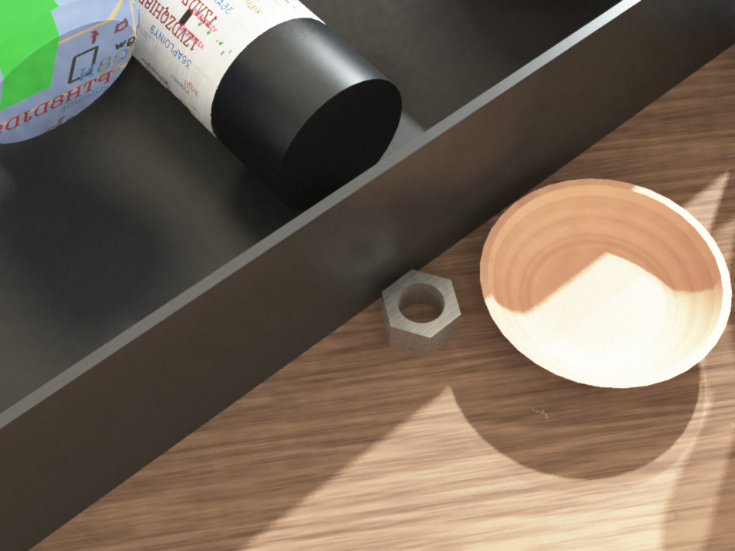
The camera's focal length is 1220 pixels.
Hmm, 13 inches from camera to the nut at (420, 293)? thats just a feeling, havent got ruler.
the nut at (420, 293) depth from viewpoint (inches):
18
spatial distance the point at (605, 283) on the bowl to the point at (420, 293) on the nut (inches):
3
